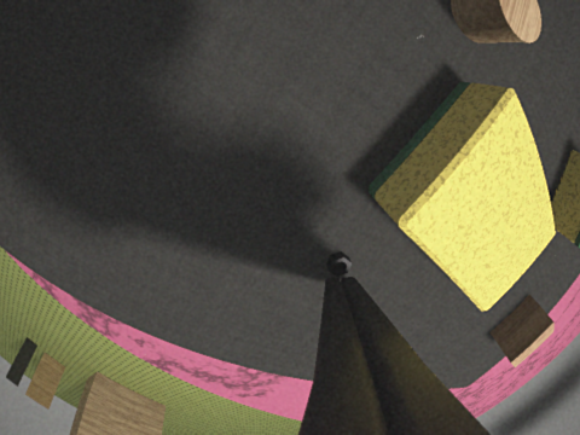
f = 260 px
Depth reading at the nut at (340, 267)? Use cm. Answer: 11.9 cm
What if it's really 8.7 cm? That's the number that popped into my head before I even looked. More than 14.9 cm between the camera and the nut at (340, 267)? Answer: no
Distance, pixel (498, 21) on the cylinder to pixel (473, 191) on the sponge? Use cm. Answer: 6.4 cm
